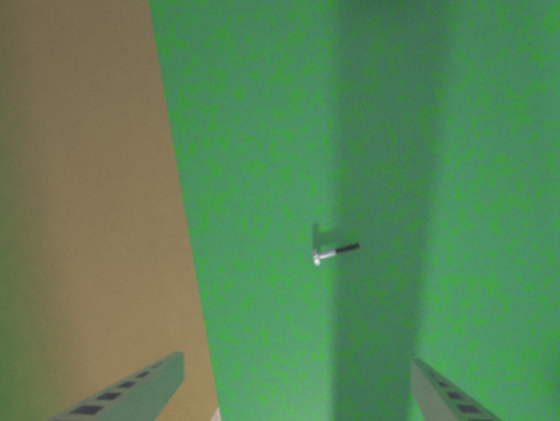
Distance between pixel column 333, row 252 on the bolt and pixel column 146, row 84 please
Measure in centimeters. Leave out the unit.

38.4

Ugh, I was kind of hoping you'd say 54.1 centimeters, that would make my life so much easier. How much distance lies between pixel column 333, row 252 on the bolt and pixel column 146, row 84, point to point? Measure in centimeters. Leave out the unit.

38.4

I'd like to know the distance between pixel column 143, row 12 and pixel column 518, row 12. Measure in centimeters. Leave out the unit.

49.7

